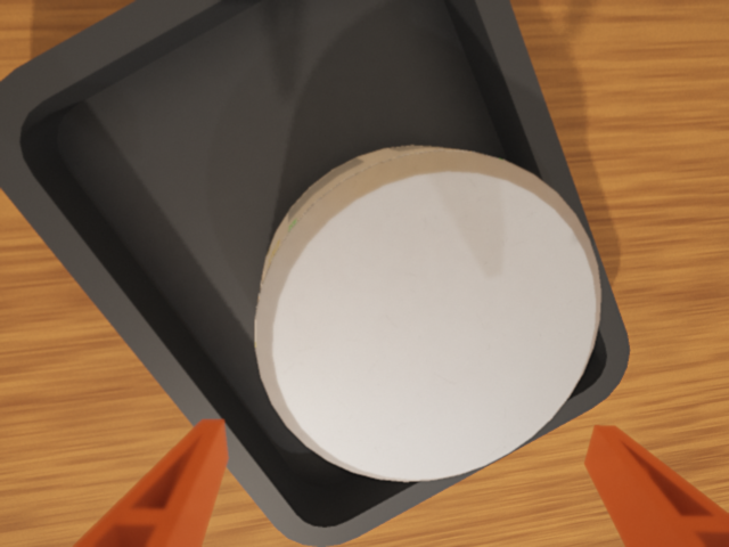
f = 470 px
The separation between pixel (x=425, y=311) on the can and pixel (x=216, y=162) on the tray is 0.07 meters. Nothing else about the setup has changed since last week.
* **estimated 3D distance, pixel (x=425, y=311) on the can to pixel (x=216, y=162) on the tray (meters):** 0.07
